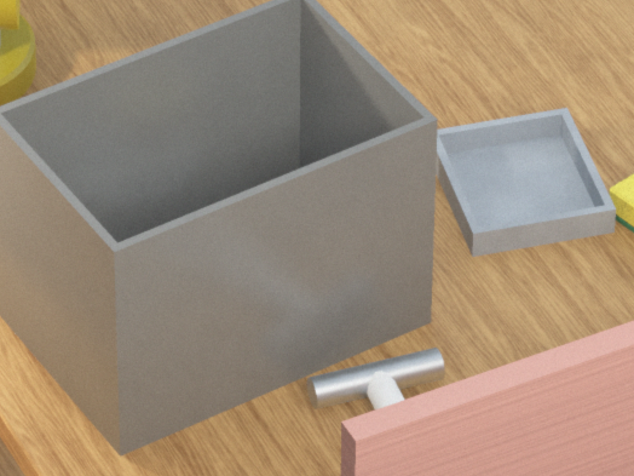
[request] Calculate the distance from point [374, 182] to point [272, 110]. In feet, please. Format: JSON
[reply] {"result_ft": 0.7}
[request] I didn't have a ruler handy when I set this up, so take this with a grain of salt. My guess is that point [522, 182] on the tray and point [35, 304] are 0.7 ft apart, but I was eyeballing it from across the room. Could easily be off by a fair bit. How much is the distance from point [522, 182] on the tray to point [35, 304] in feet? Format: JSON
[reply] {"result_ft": 1.5}
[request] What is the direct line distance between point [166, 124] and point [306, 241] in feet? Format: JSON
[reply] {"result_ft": 0.6}
